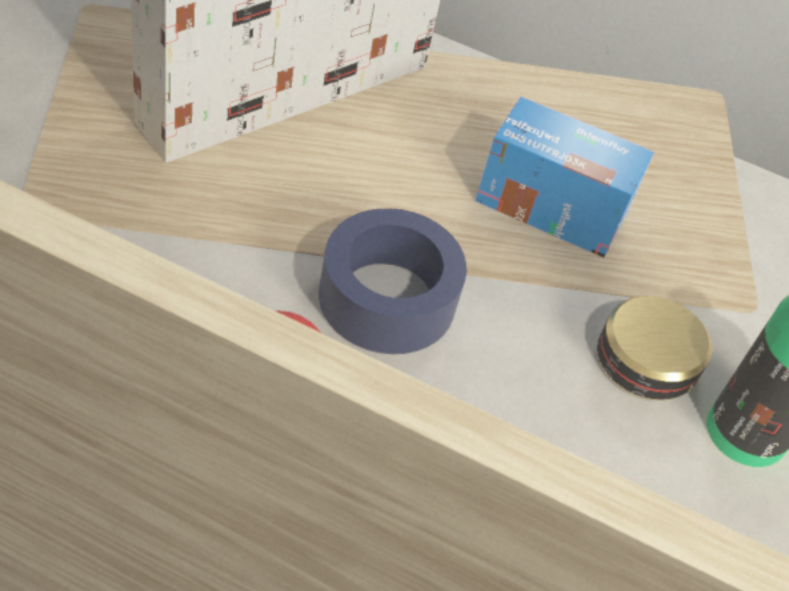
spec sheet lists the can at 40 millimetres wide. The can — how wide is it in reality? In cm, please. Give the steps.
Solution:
Real size = 4.0 cm (your figure)
There's nothing to calculate: the width is 4.0 cm.
